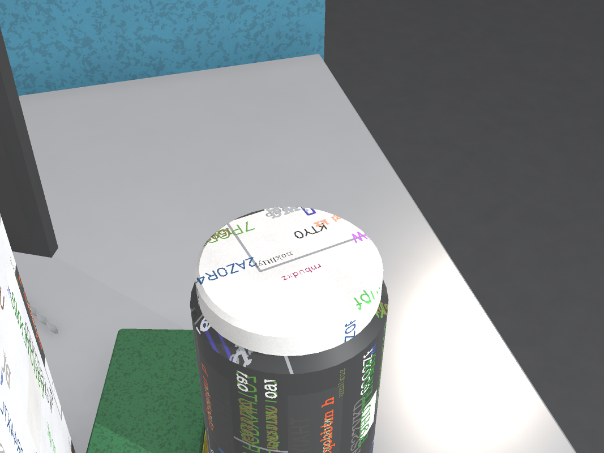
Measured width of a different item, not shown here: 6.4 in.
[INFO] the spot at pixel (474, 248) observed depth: 76.4 in.
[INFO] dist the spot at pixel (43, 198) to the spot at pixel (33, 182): 0.6 in.
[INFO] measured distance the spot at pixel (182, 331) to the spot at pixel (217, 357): 6.1 in.
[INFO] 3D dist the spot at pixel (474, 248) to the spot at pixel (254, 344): 66.2 in.
